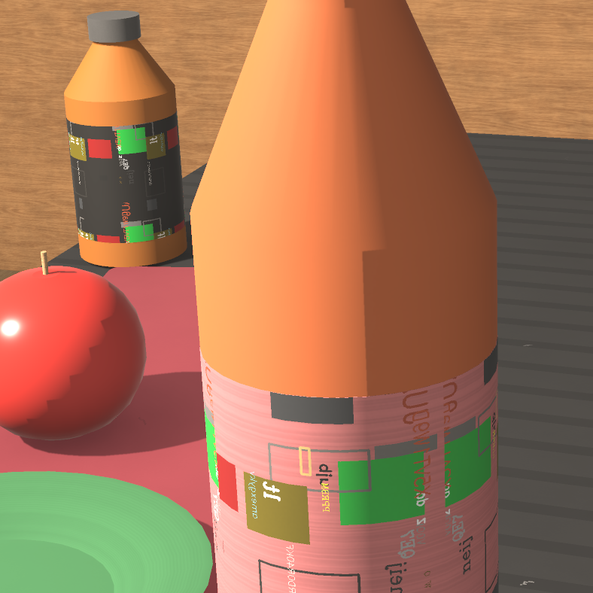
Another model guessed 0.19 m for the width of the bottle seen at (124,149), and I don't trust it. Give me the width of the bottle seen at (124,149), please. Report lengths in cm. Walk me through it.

Depth ≈ 90.8 cm
Edge pixels: (68, 143), (178, 134)
Apparent size = √((178 − 68)² + (143 − 134)²) = 110 px
Focal length ≈ 1560 px
True size = depth × apparent size ÷ focal length = 90.8 × 110 ÷ 1560 = 6.4 cm
